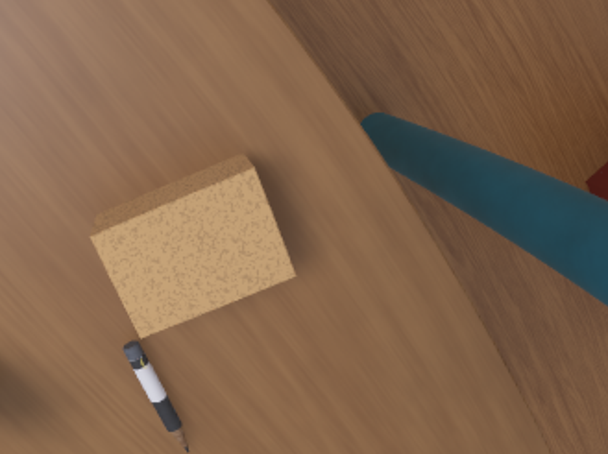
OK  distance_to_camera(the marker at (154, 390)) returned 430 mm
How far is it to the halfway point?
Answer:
215 mm.
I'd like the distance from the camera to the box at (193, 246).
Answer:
368 mm.
